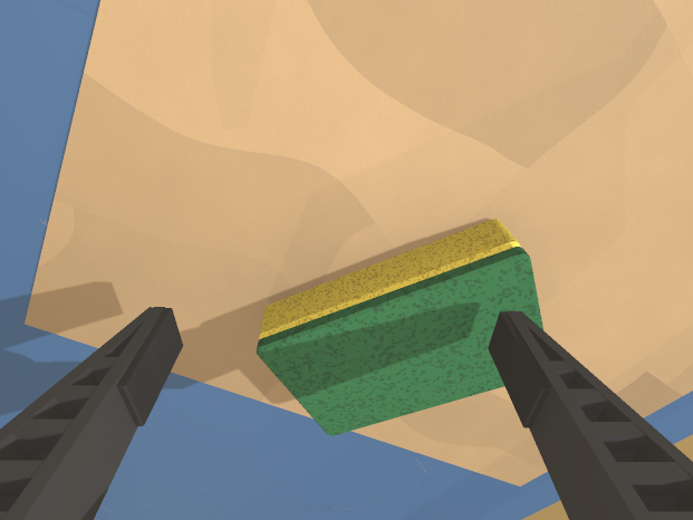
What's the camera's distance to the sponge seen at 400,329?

127 mm

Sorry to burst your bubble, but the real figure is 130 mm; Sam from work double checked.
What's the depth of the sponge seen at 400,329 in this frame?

130 mm

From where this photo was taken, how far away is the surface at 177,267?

142 mm

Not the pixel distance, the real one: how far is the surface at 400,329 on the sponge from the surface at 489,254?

39 mm

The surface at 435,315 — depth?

127 mm

